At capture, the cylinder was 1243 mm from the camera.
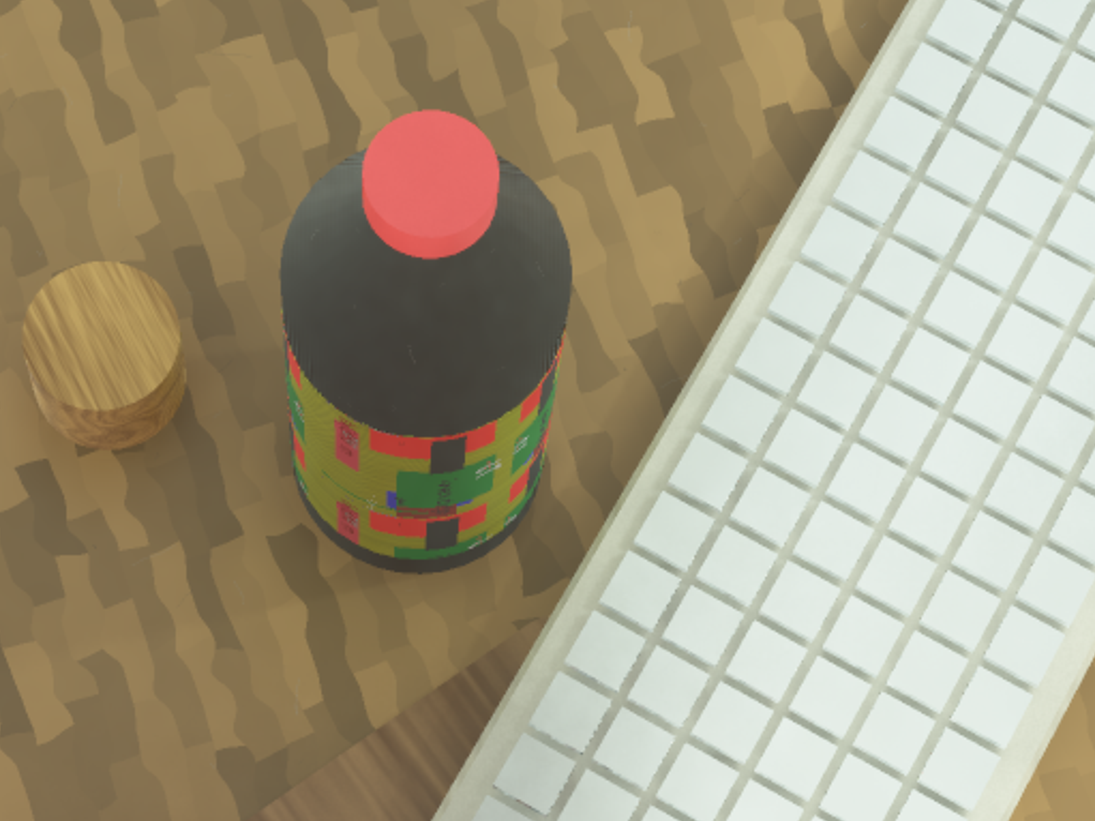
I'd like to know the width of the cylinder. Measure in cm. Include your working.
Depth = 124.3 cm, as given
Opposite edges: (29, 370), (180, 340)
Size in the image = sqrt((180 - 29)^2 + (370 - 340)^2) = 154 px
Focal length: about 3500 px
Physical size = depth * size in the image / focal length = 124.3 * 154 / 3500 = 5.5 cm
